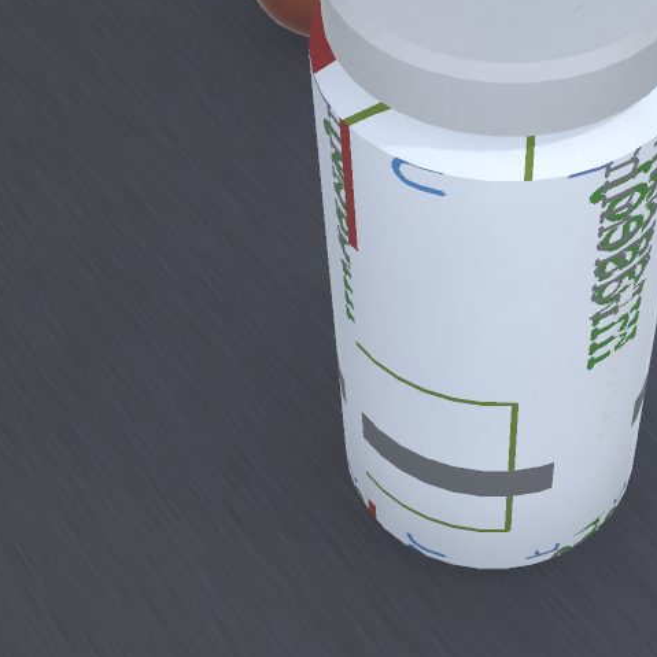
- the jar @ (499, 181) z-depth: 22.8cm
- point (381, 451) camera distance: 30.6cm
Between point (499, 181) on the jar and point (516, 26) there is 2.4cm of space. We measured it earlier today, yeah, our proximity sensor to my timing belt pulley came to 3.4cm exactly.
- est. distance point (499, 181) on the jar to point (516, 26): 2.4cm
